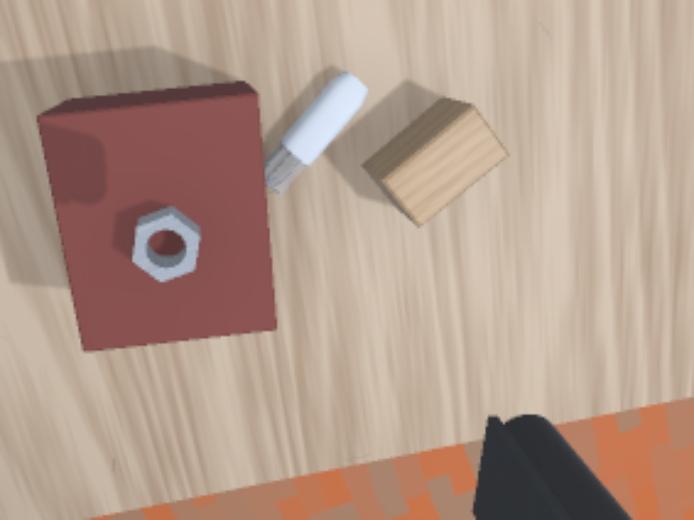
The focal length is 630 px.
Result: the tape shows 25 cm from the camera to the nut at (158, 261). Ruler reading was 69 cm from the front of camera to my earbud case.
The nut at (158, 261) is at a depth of 25 cm.
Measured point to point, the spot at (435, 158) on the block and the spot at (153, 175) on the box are 13.3 cm apart.
